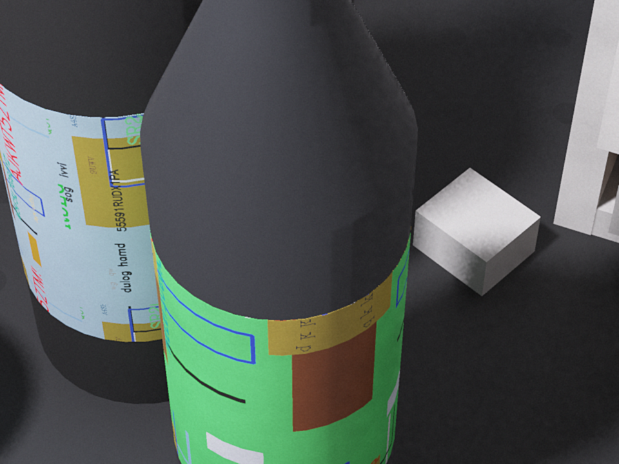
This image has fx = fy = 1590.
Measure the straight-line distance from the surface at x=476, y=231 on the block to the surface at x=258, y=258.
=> 8.8 inches
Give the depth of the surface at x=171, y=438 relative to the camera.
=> 23.2 inches
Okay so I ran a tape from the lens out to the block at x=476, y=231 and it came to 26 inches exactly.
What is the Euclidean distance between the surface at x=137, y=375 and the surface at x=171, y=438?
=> 1.1 inches
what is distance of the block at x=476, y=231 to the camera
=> 26 inches
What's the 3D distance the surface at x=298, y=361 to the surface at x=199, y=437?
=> 2.7 inches
